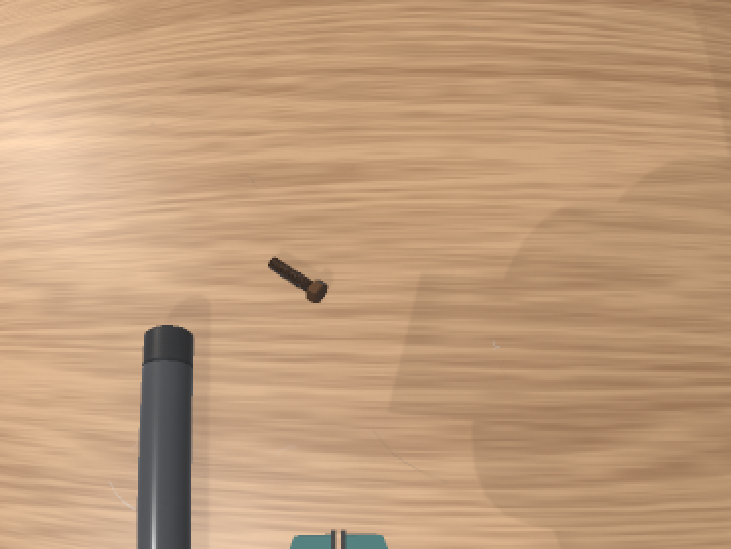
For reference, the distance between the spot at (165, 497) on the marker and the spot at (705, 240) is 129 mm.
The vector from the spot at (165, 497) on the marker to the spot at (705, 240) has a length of 129 mm.
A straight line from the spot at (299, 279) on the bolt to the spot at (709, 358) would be 90 mm long.
